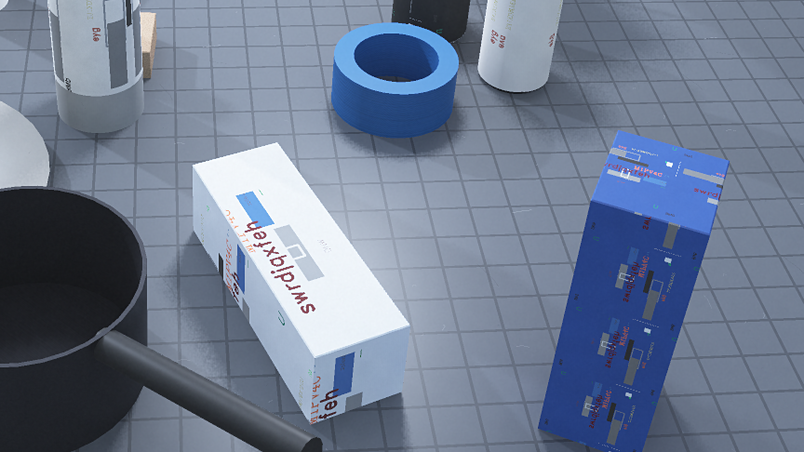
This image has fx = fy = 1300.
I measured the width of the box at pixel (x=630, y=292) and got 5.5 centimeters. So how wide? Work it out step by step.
Actual size = 5.5 cm (given)
No estimate is needed, so the answer is 5.5 cm.
